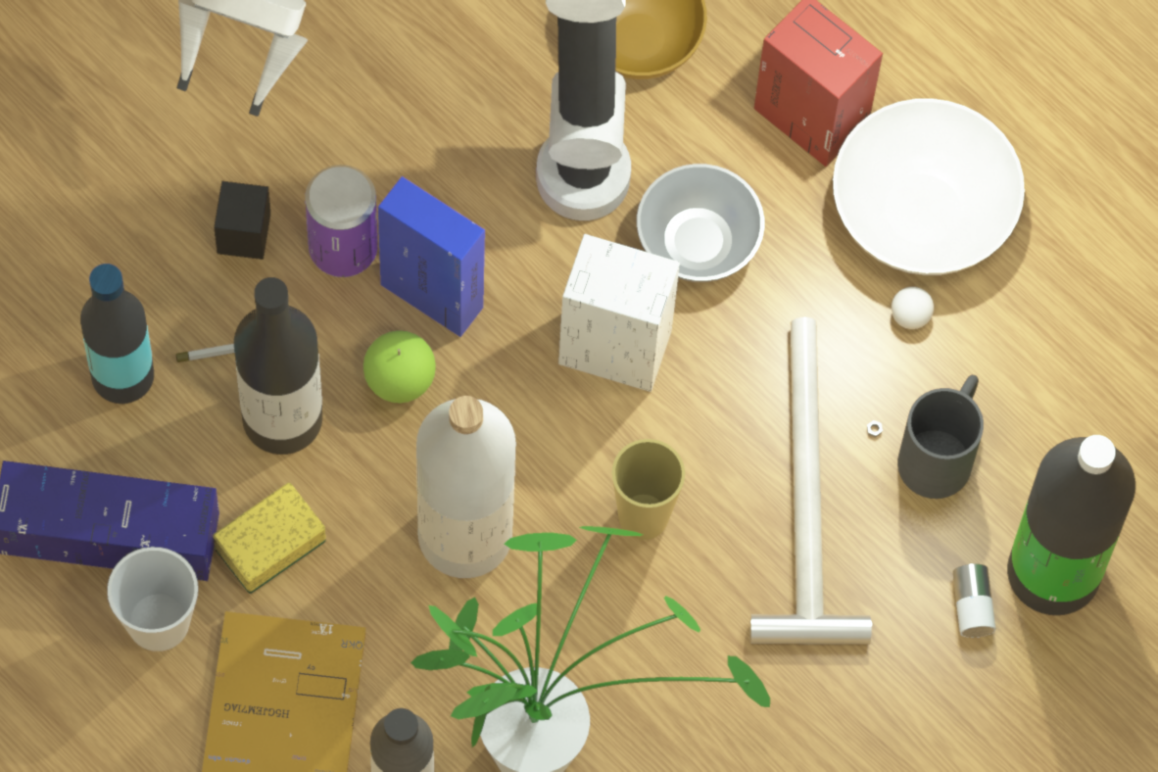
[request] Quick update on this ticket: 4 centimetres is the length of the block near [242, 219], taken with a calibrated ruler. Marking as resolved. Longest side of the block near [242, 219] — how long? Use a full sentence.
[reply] Along its longest axis, the block near [242, 219] measures 4 centimetres.
